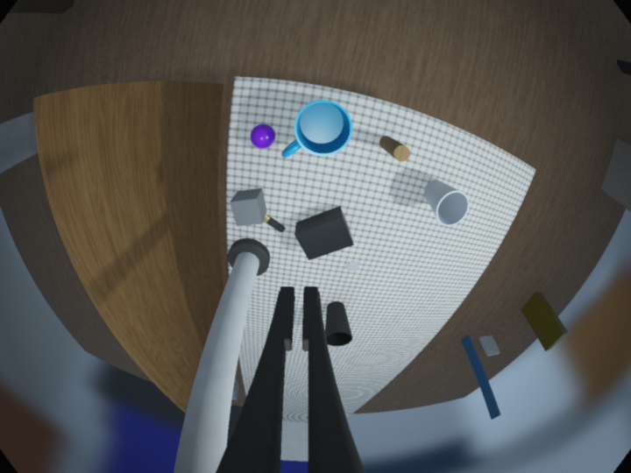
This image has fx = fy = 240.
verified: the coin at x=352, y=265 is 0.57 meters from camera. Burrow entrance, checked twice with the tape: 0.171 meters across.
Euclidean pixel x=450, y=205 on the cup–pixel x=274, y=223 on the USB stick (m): 0.375
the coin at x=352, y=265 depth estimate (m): 0.57
